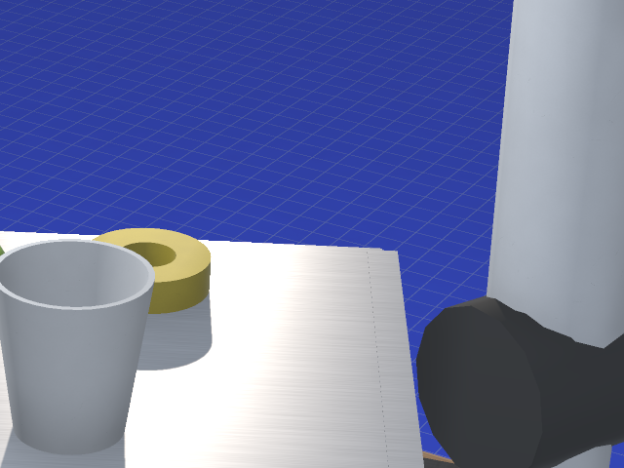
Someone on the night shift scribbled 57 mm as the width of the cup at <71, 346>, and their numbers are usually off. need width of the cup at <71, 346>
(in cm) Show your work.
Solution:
Distance from the camera: about 120.6 cm
Edge pixels: (3, 356), (142, 336)
Size in the image = sqrt((142 - 3)^2 + (356 - 336)^2) = 140 px
Focal length: about 2530 px
True size = distance from the camera * size in the image / focal length = 120.6 * 140 / 2530 = 6.7 cm
